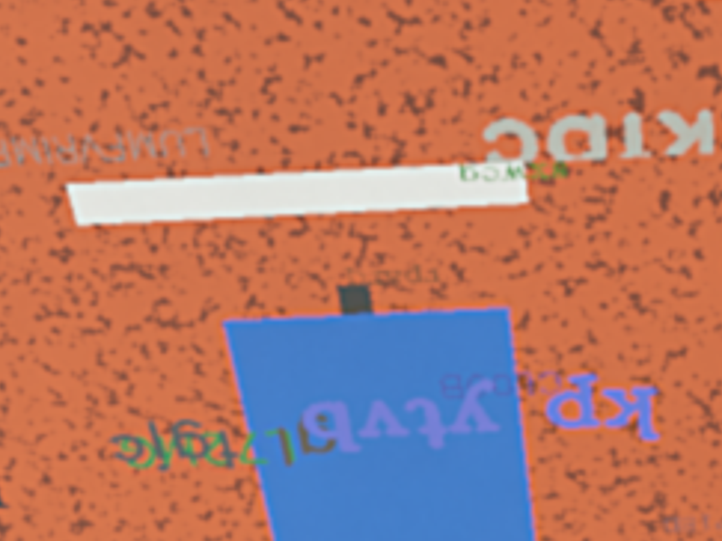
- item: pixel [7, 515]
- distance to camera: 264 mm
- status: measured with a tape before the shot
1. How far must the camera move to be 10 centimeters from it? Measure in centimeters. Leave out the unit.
16.4
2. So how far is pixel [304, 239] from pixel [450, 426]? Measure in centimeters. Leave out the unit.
3.6
